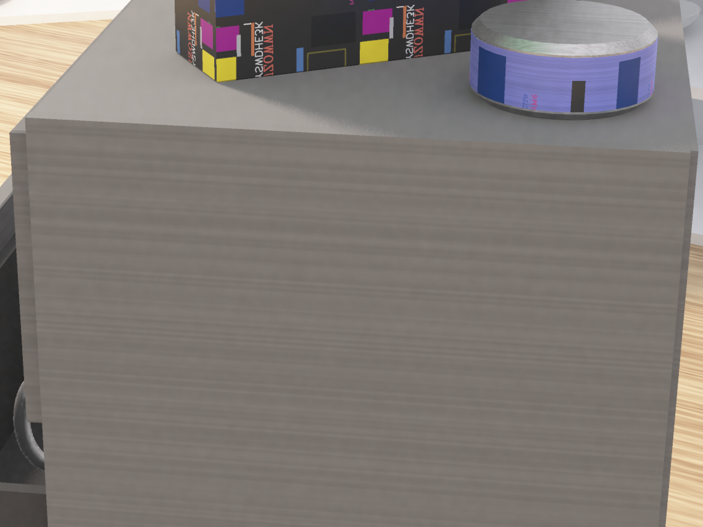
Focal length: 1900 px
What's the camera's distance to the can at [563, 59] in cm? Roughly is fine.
I'd say 83 centimetres.

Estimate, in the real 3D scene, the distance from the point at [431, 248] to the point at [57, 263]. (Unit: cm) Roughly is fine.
My estimate is 17 centimetres.

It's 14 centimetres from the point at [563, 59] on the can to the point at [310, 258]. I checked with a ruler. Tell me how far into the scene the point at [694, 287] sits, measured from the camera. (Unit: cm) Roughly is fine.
The depth is 188 centimetres.

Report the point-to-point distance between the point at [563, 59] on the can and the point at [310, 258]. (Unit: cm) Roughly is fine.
14 centimetres

